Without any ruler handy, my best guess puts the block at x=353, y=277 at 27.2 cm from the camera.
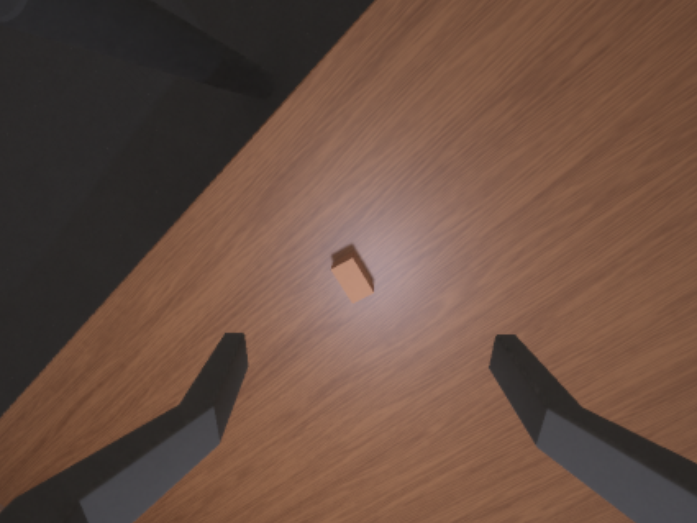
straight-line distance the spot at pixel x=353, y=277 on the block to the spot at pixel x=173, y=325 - 24.4 cm
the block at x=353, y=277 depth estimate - 37.8 cm
